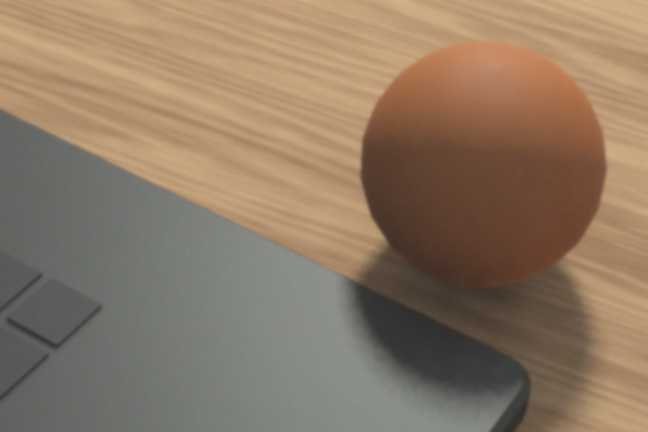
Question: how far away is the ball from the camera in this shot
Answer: 33.4 cm.

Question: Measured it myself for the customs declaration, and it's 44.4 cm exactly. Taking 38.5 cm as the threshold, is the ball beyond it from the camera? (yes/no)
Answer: Yes.

